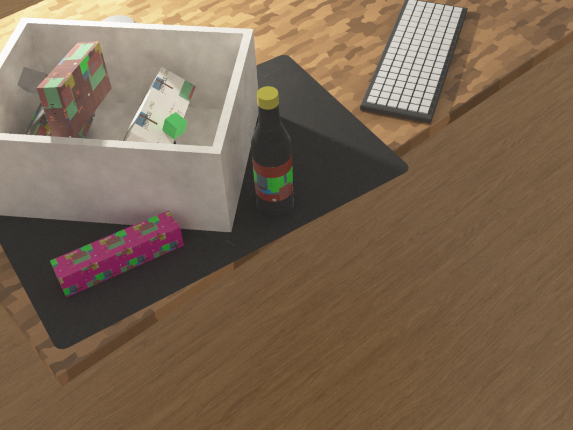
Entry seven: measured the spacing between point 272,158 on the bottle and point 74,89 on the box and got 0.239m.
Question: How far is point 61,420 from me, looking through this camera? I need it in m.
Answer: 1.493m

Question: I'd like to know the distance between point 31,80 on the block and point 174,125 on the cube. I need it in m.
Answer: 0.201m

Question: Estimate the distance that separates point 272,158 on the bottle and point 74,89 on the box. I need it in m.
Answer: 0.239m

